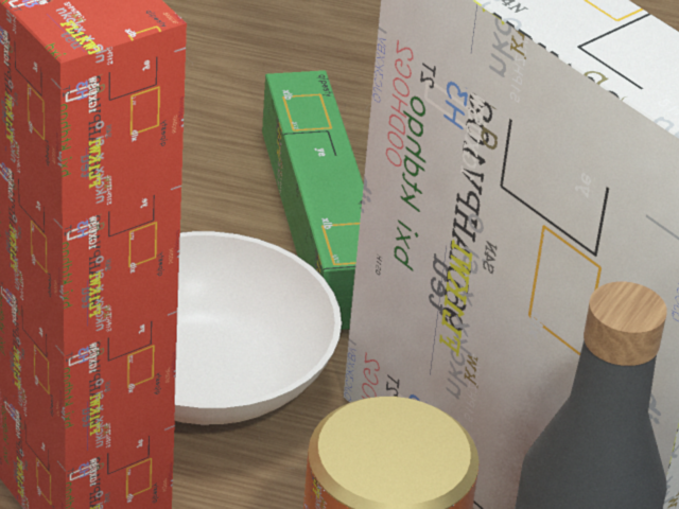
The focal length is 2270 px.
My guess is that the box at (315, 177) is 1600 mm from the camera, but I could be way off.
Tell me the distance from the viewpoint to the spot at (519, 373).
1032 mm or so.
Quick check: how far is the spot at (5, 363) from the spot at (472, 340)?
They're about 215 mm apart.
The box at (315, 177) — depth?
Its depth is about 1229 mm.
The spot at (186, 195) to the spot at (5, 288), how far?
It's about 283 mm.
